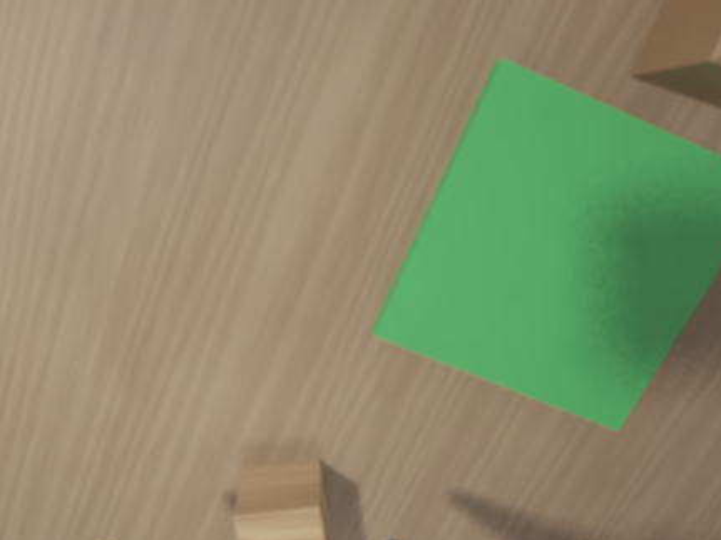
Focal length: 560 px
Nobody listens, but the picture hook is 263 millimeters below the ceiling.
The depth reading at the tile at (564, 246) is 164 millimeters.
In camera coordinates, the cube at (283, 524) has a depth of 158 millimeters.
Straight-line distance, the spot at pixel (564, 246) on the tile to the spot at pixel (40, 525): 192 millimeters.
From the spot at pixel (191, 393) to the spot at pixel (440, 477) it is 86 millimeters.
